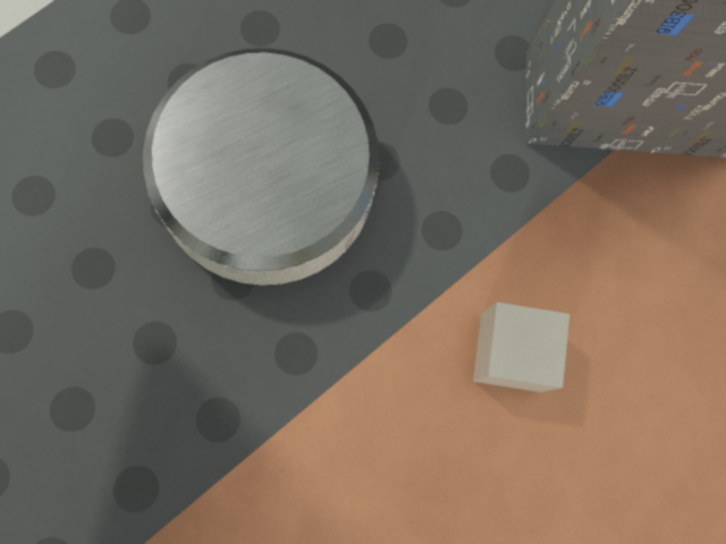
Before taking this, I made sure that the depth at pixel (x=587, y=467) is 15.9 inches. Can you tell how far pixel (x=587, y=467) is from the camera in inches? 15.9 inches
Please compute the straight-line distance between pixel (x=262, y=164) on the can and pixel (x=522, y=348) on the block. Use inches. 6.1 inches
